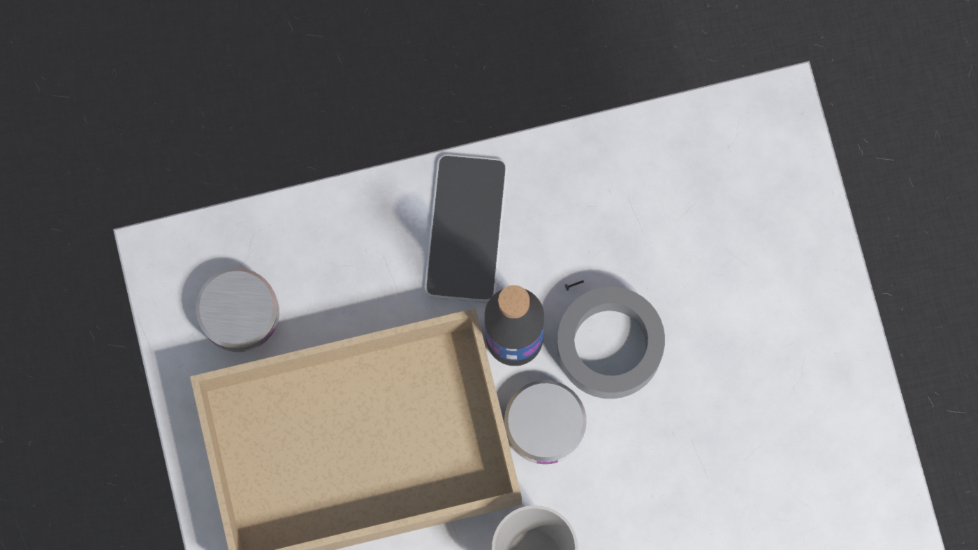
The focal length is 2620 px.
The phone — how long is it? The true length of the phone, not its pixel size, is 0.15 m.
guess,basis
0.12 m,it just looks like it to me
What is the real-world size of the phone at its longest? The longest visible dimension of the phone is 0.15 m.
